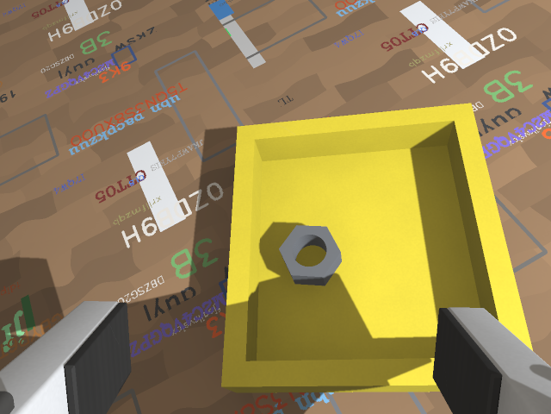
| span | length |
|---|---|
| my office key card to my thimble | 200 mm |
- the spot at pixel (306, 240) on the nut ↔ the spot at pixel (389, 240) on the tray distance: 31 mm
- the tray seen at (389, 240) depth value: 166 mm
